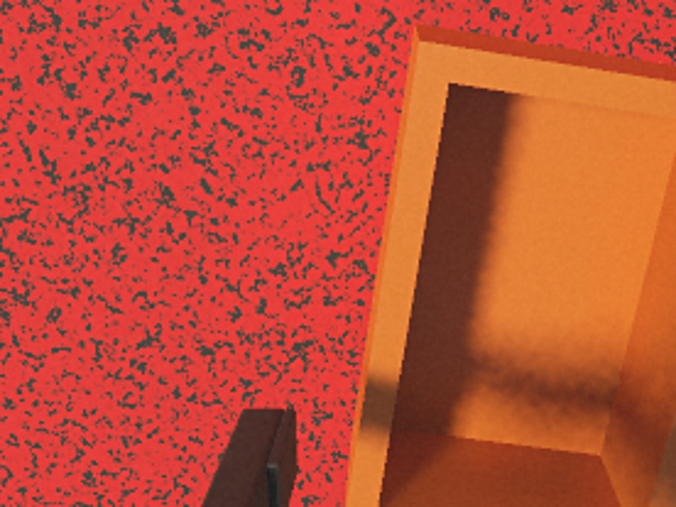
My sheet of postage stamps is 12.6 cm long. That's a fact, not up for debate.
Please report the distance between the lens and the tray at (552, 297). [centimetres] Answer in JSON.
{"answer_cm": 19.6}

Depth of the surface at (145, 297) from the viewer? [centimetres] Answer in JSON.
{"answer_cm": 20.5}

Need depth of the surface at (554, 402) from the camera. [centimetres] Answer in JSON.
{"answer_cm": 20.4}

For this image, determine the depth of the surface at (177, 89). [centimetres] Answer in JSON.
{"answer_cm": 19}

